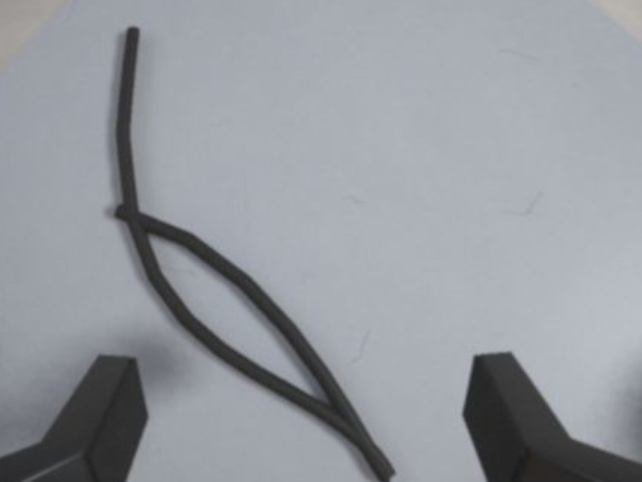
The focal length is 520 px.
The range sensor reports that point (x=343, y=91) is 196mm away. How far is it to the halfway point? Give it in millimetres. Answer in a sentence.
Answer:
That would be 98mm.
